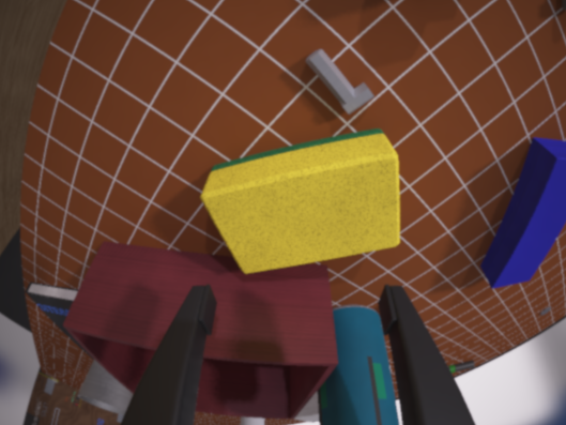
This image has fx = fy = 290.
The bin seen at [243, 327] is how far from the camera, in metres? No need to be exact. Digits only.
0.17
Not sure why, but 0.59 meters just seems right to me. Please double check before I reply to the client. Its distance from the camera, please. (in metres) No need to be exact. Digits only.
0.17
